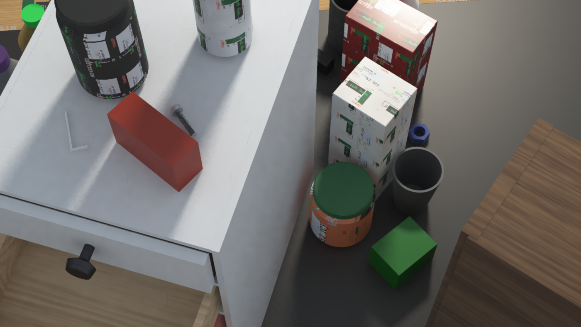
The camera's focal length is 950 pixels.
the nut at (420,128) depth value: 133.9 cm
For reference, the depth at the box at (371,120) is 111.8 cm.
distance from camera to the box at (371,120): 111.8 cm
